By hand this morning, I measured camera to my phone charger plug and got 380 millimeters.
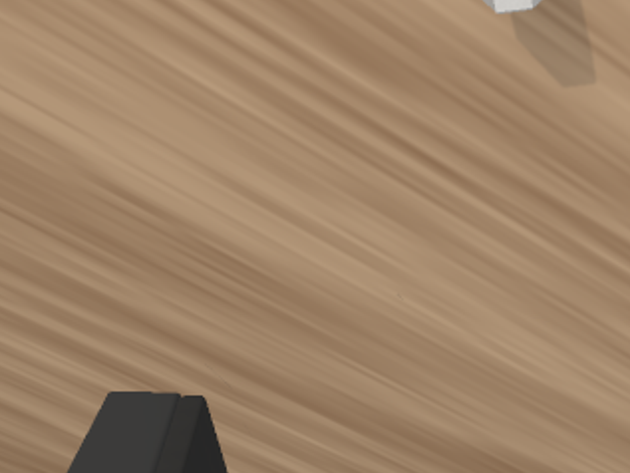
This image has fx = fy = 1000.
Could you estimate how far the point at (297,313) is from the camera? Approx. 282 millimeters
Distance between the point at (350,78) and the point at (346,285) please Approx. 64 millimeters
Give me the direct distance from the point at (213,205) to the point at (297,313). Approx. 40 millimeters
